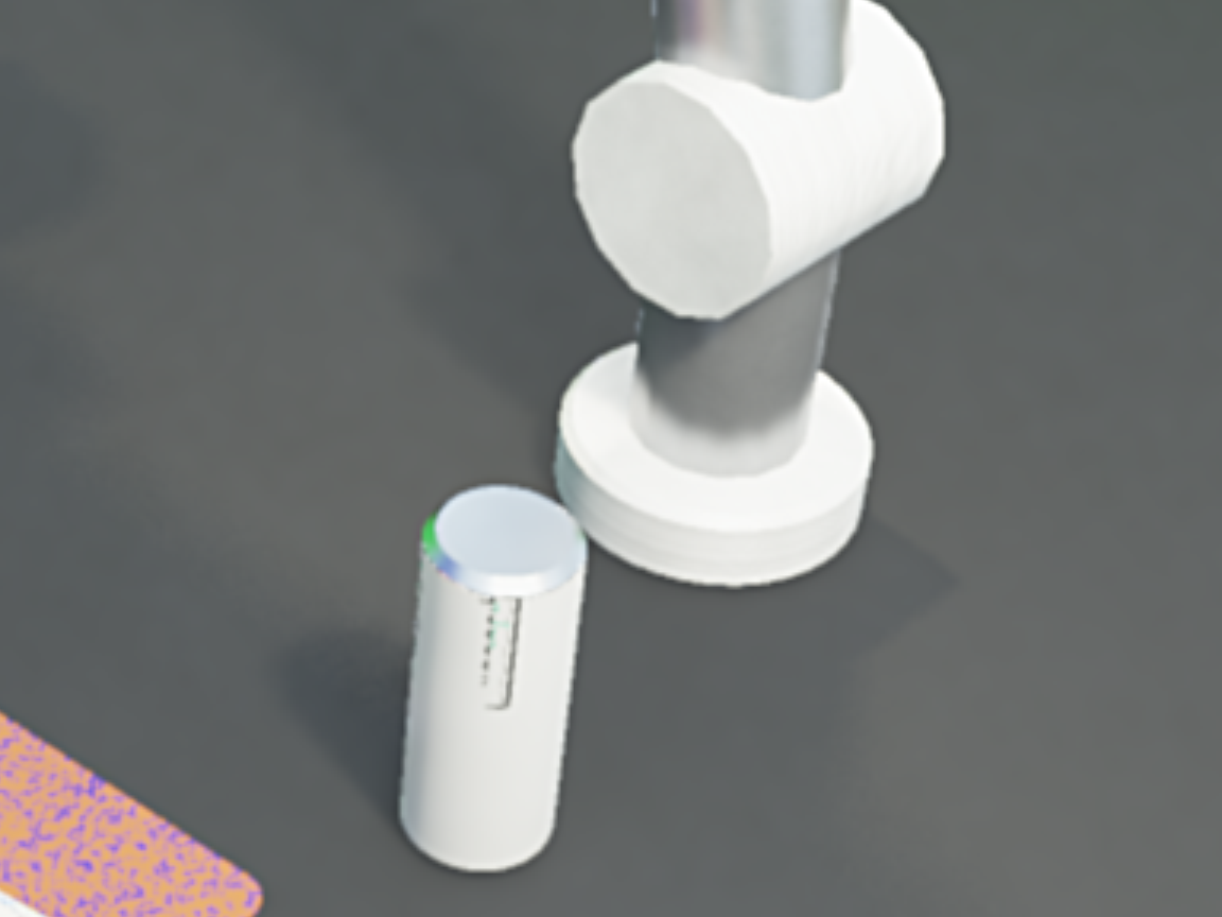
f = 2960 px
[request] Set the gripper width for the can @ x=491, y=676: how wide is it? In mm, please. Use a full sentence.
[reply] The can @ x=491, y=676 has a width of 52 mm.
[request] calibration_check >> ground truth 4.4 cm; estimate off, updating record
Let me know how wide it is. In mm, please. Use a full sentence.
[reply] The can @ x=491, y=676 measures 44 mm across.
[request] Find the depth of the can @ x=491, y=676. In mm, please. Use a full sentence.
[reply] In camera coordinates, the can @ x=491, y=676 has a depth of 809 mm.
